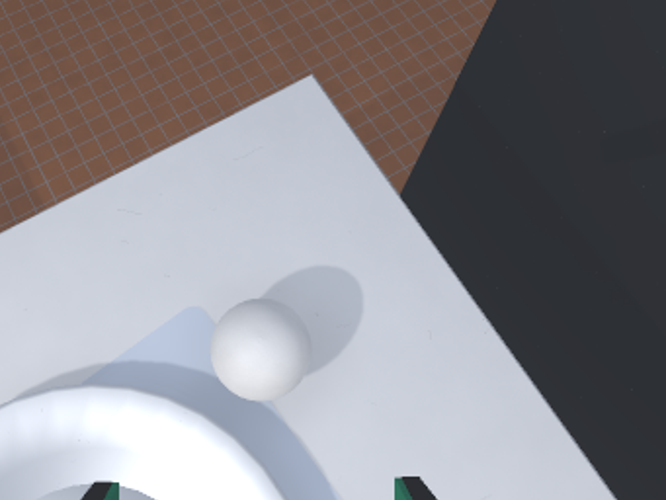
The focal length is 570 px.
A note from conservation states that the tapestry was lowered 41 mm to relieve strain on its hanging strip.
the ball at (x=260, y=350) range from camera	310 mm
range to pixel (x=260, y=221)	398 mm
